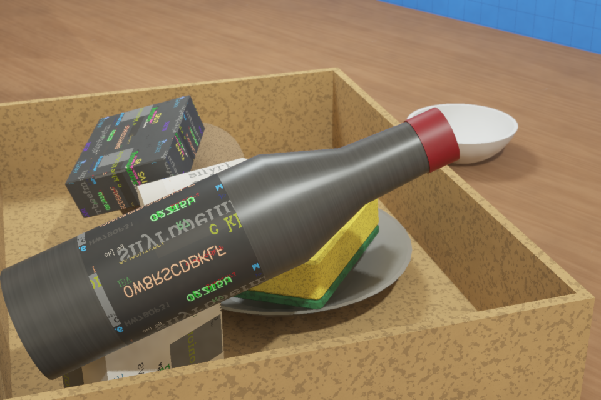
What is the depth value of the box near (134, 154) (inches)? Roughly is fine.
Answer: 24 inches
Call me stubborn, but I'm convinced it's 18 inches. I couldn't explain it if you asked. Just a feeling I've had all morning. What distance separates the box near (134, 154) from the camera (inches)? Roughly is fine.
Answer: 24 inches
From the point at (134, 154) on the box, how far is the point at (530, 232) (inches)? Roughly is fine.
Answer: 12 inches
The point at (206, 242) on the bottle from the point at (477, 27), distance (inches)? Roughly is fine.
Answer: 33 inches
